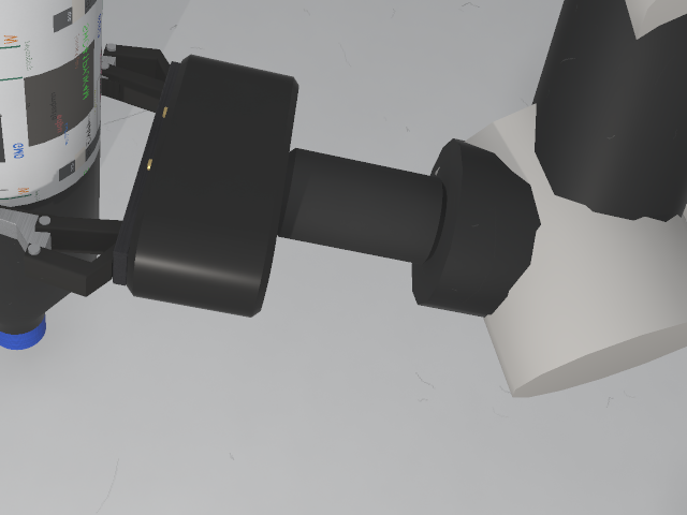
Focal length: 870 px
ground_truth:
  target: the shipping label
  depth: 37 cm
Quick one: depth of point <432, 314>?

54.8 cm

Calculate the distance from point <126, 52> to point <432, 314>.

24.4 cm

